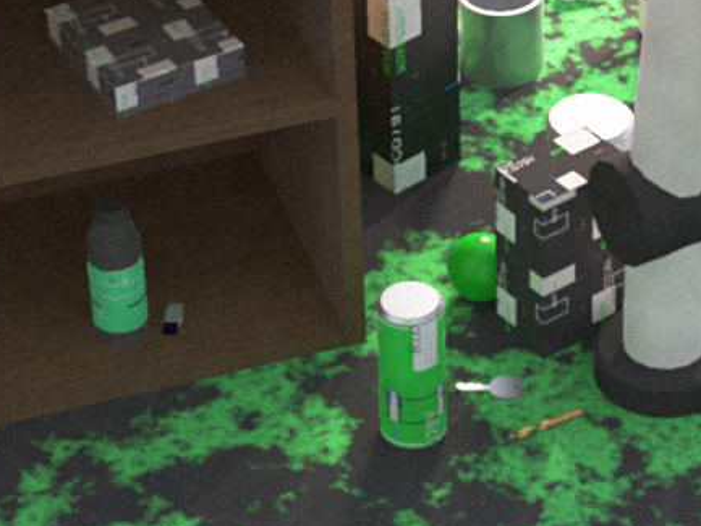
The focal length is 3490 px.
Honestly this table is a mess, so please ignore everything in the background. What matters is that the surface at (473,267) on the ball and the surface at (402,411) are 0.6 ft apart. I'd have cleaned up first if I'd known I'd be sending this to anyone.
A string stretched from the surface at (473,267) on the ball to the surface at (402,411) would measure 0.6 ft.
